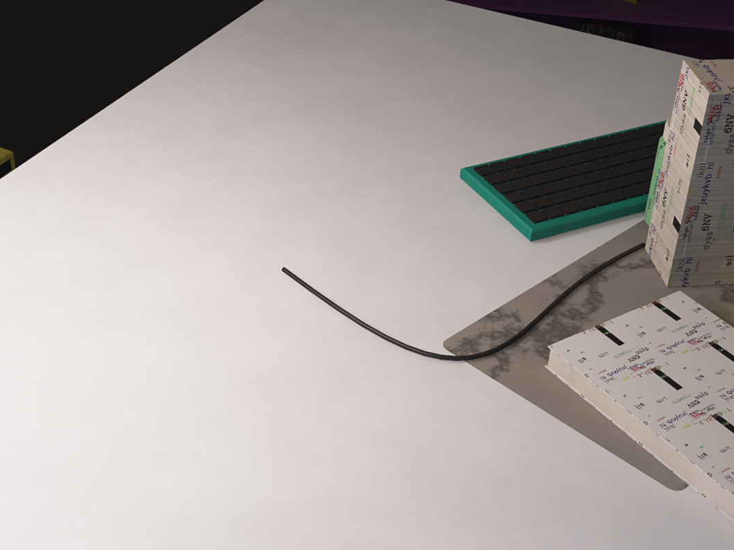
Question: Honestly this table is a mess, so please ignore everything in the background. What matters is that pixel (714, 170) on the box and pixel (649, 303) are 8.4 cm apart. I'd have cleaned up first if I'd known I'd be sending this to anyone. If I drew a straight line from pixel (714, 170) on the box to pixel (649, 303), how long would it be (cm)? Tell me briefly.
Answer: 8.4 cm, as you mentioned.

